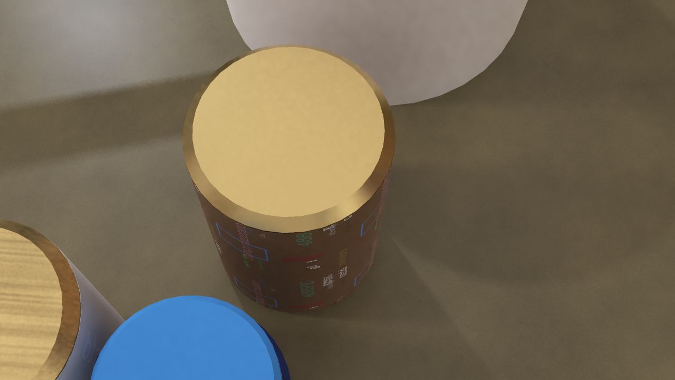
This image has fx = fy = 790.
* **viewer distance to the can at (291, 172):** 26 centimetres
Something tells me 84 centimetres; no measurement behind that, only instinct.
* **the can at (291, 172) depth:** 26 centimetres
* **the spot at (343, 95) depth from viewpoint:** 28 centimetres
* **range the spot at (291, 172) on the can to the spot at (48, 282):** 8 centimetres
